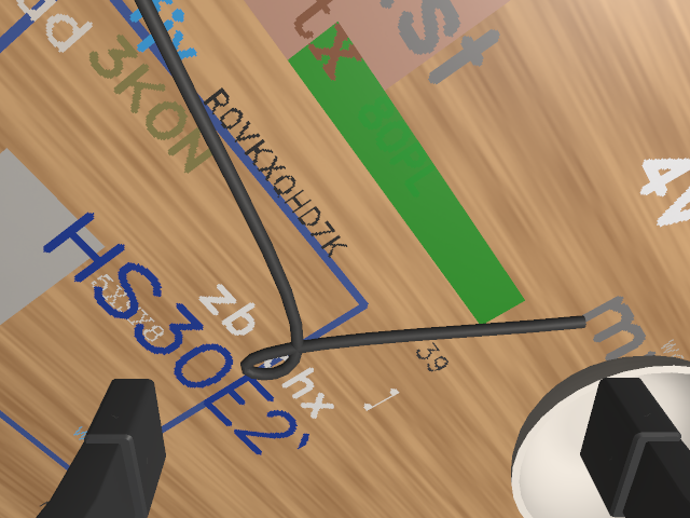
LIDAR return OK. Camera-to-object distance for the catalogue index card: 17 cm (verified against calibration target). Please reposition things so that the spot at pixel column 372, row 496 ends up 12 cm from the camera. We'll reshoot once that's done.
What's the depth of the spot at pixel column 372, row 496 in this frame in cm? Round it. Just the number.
28

